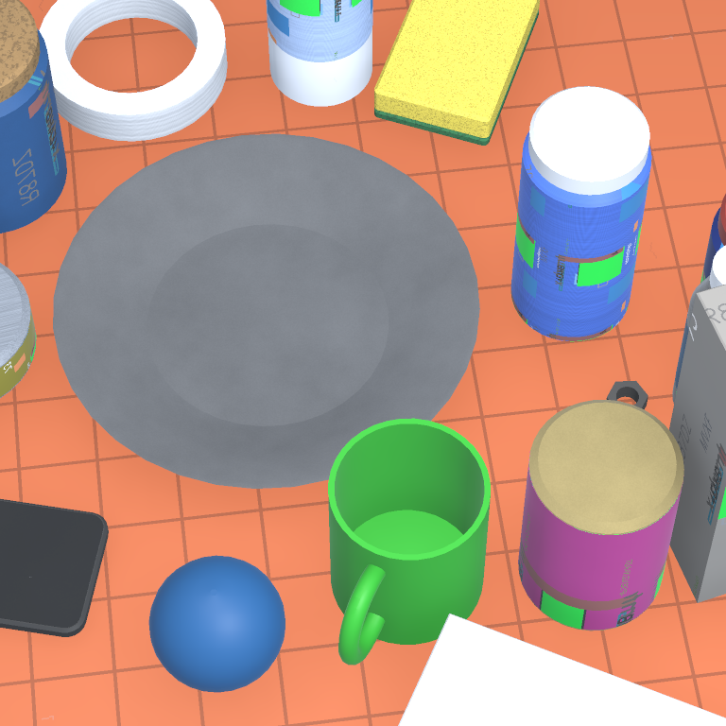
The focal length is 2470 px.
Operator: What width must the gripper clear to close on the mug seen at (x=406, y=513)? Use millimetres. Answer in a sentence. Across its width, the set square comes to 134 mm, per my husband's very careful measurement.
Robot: I'd put it at 76 mm.
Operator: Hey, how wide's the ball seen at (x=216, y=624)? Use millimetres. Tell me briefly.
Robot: 65 mm, roughly.
